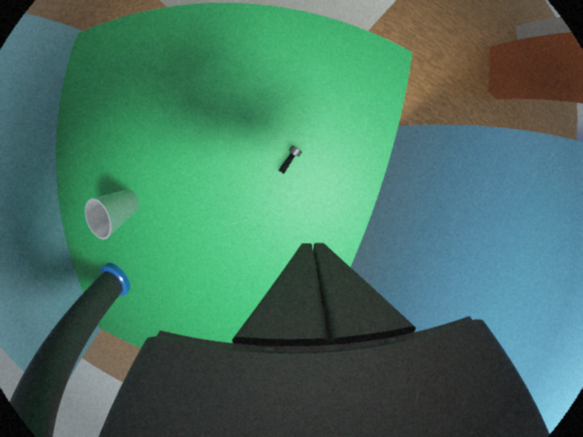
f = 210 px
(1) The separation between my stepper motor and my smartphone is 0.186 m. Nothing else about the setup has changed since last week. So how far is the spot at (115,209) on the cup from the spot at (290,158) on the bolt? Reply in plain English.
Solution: About 0.283 m.
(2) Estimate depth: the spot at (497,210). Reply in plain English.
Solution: I'd estimate 0.333 m.
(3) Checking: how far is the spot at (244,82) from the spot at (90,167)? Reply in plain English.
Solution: Roughly 0.356 m.
